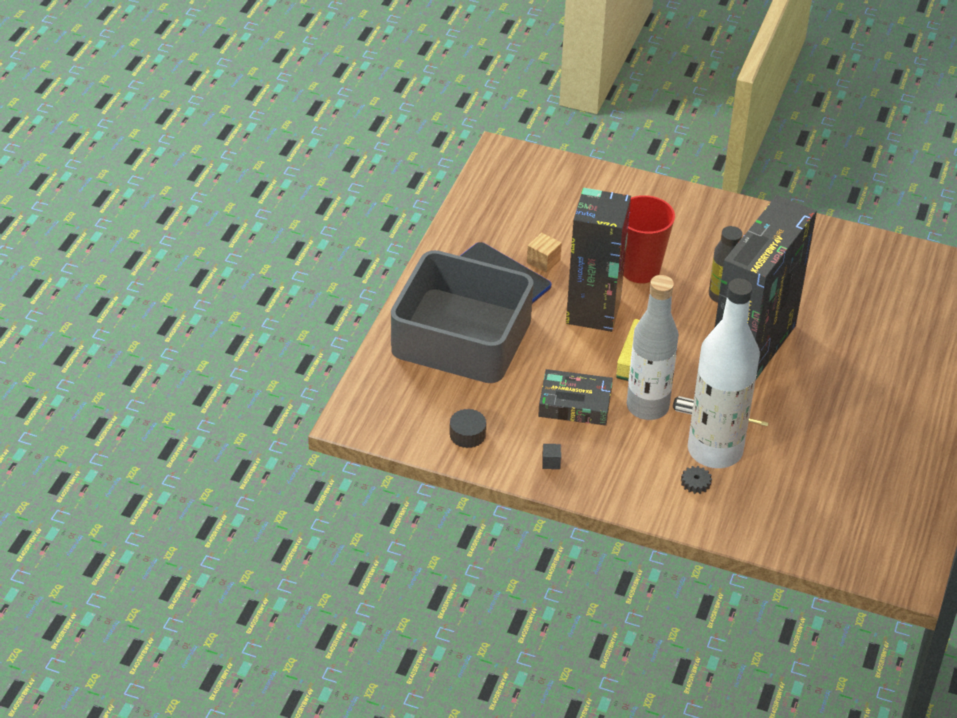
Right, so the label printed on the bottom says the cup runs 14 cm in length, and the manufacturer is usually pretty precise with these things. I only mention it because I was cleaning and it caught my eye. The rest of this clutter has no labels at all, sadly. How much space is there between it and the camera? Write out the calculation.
Physical size ≈ 14.0 cm, as given
Opposite edges: (645, 283), (654, 196)
Size in pixels = √((654 − 645)² + (283 − 196)²) = 87 px
Focal length ≈ 2060 px
Distance = focal length × physical size / size in pixels = 2060 × 14.0 / 87 = 331.5 cm
